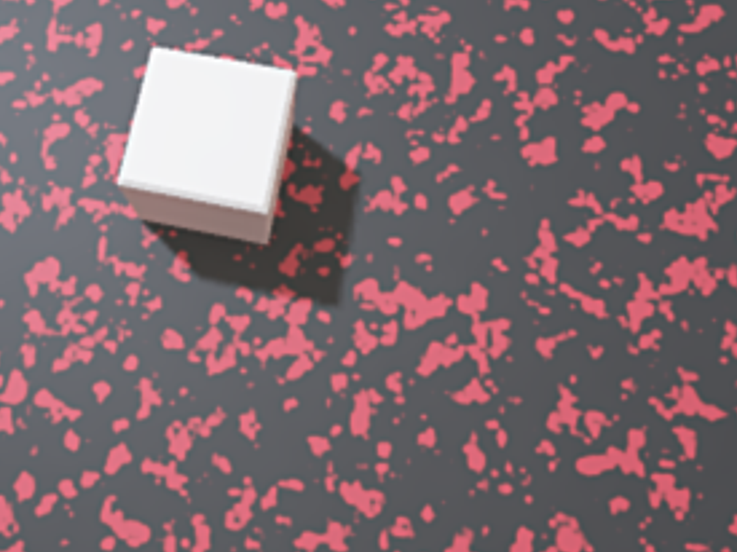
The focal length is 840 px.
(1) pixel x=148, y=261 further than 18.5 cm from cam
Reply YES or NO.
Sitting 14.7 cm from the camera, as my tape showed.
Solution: NO
